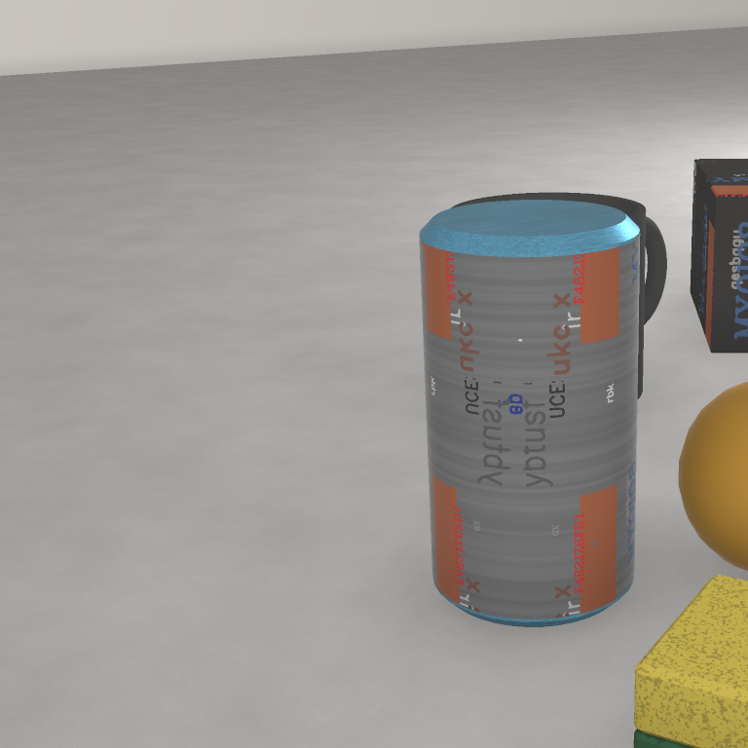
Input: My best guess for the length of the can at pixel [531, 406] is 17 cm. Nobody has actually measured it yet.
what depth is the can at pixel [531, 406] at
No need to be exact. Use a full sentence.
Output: The can at pixel [531, 406] sits 35 cm from the camera.
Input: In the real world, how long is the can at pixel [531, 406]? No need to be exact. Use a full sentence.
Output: The true length of the can at pixel [531, 406], not its pixel size, is 13 cm.
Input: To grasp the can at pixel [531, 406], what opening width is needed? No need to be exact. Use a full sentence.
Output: The physical width of the can at pixel [531, 406] comes out to 6 cm.
